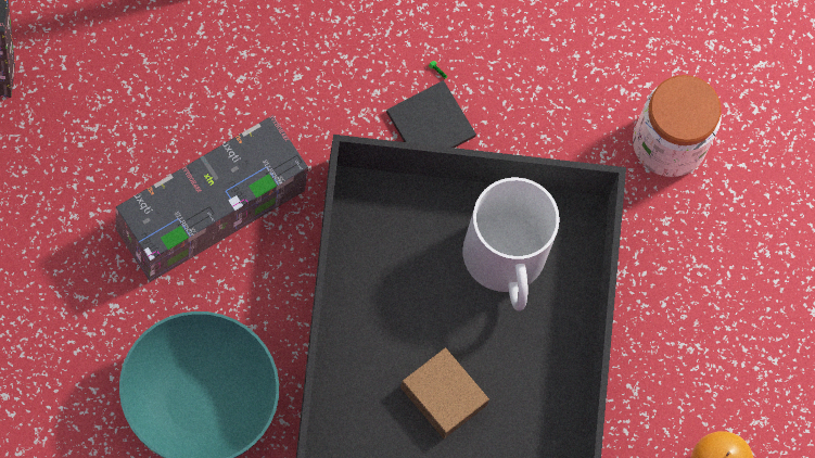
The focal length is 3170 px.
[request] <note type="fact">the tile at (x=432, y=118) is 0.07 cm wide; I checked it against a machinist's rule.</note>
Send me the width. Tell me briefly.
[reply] I think there's been a mix-up: it looks like 0.07 m, not 0.07 cm.
